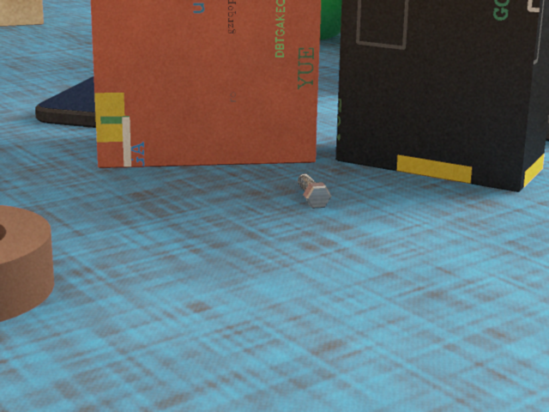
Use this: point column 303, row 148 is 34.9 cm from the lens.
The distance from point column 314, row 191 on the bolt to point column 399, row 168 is 4.8 cm.
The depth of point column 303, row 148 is 34.9 cm.
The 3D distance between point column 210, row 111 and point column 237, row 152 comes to 1.7 cm.
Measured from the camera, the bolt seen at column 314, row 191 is 30.6 cm away.
